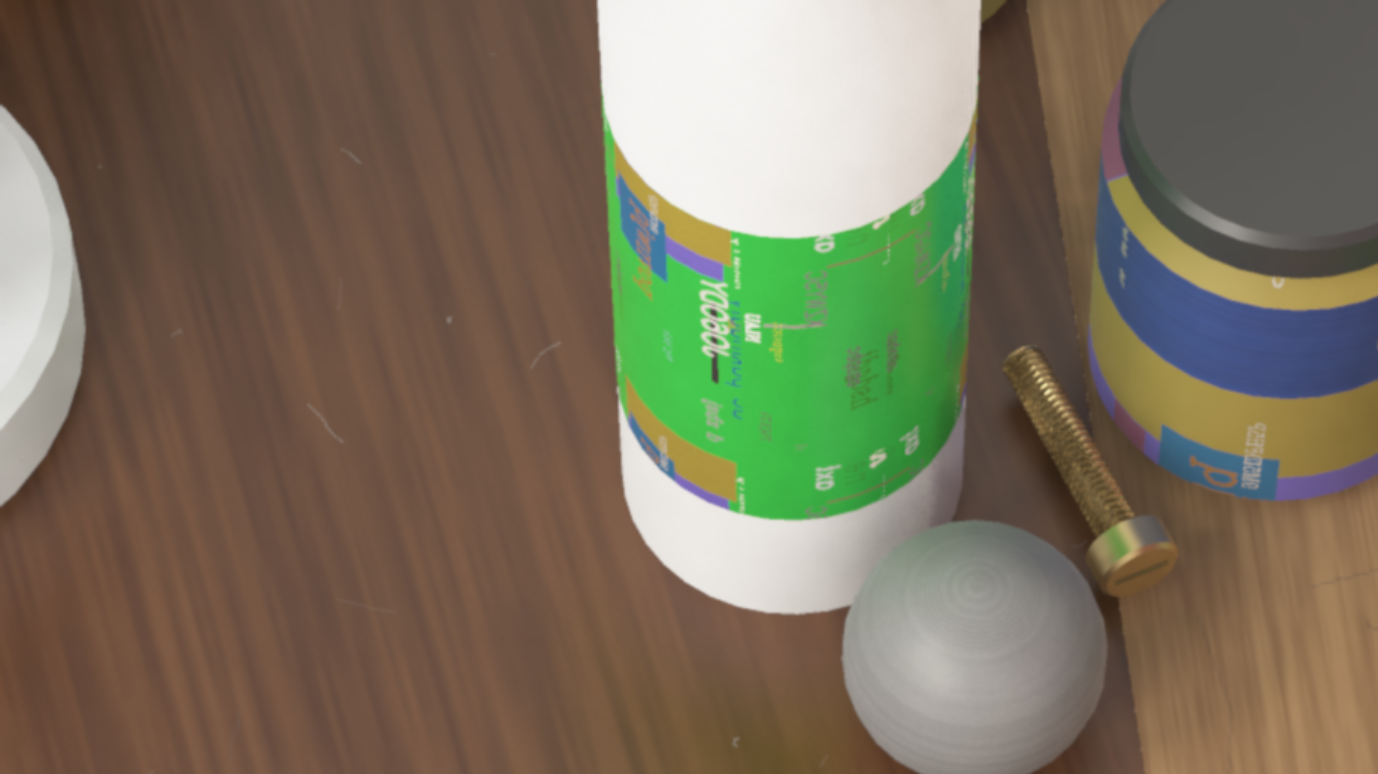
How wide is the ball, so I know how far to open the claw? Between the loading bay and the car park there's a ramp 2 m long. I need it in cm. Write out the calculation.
Distance from the camera ≈ 134.8 cm
Opposite edges: (856, 712), (1091, 594)
Apparent size = sqrt((1091 - 856)^2 + (712 - 594)^2) = 263 px
Focal length ≈ 6350 px
Real size = distance from the camera * apparent size / focal length = 134.8 * 263 / 6350 = 5.6 cm
